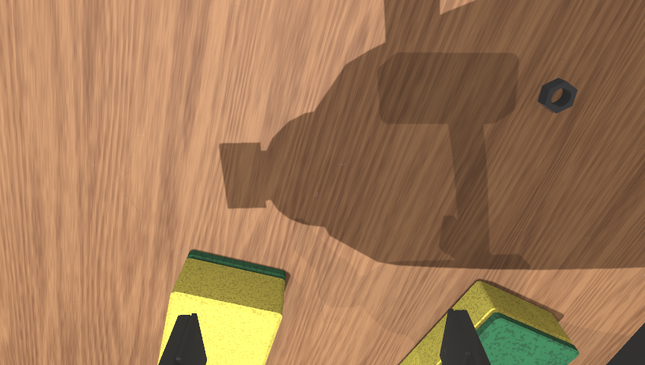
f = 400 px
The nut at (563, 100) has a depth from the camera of 7.2 inches.
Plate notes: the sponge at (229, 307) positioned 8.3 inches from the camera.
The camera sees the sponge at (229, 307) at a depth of 8.3 inches.
